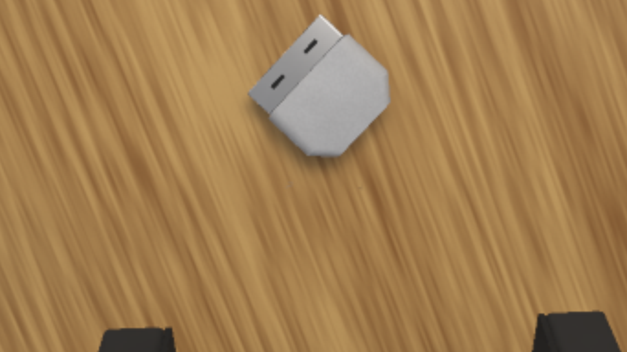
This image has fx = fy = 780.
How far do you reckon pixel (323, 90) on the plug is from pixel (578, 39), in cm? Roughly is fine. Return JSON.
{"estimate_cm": 7}
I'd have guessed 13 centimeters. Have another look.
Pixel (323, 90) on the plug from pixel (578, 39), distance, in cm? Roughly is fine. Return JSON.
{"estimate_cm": 7}
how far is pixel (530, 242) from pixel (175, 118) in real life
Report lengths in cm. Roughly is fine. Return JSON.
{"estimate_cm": 10}
